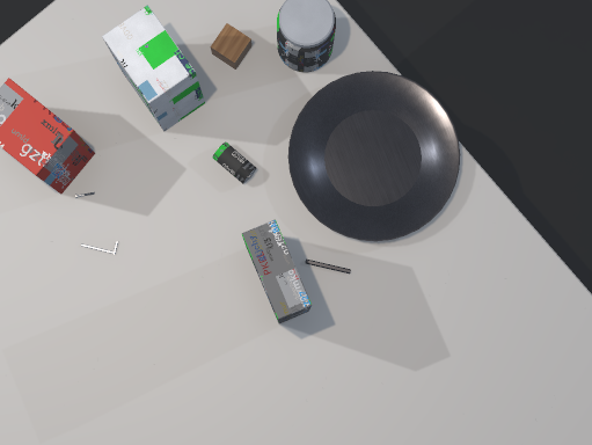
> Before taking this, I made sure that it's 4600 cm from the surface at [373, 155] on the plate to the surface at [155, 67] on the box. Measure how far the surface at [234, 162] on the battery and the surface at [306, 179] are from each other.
9 cm
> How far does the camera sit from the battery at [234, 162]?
151 cm
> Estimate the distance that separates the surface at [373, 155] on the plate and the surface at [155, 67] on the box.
I think there's been a mix-up: it looks like 31 cm, not 4600 cm.
